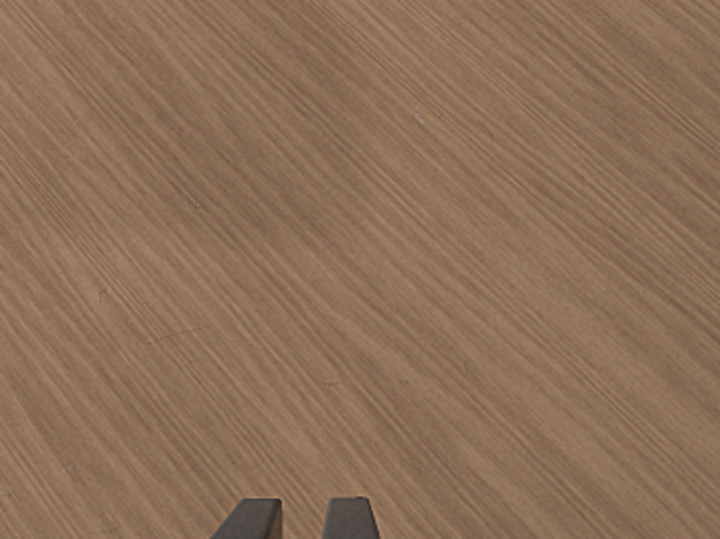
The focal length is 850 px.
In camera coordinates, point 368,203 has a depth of 0.27 m.
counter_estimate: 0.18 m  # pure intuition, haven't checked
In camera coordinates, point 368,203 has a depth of 0.27 m.
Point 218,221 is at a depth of 0.28 m.
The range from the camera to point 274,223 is 0.27 m.
